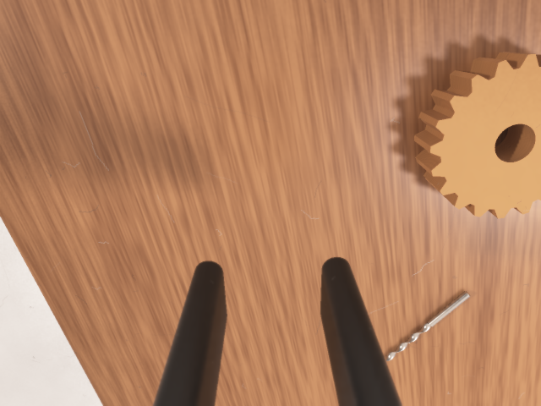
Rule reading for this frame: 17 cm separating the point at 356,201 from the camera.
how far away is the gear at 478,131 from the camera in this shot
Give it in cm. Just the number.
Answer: 13.8
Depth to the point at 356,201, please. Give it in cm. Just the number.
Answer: 17
